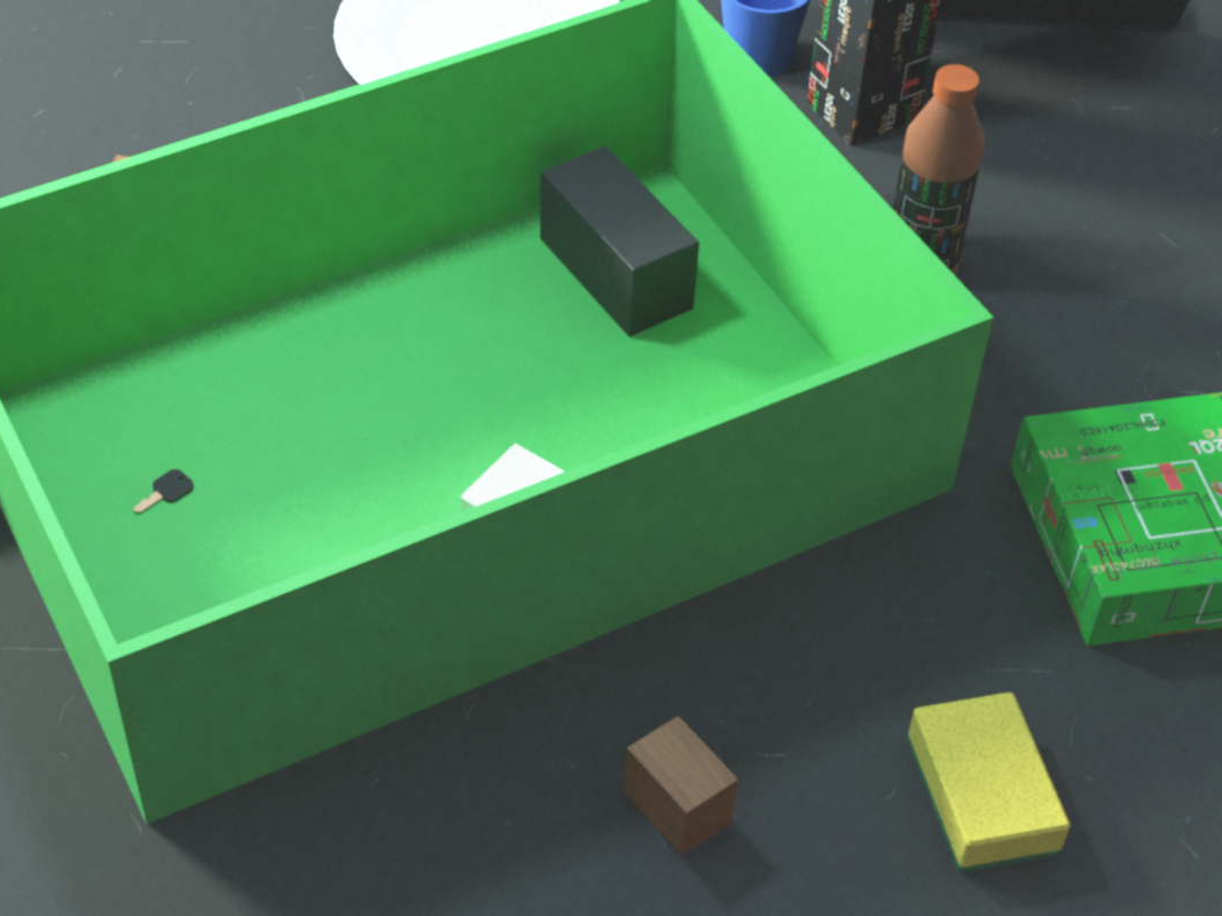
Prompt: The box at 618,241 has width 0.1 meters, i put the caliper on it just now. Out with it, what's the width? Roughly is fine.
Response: 0.1 meters

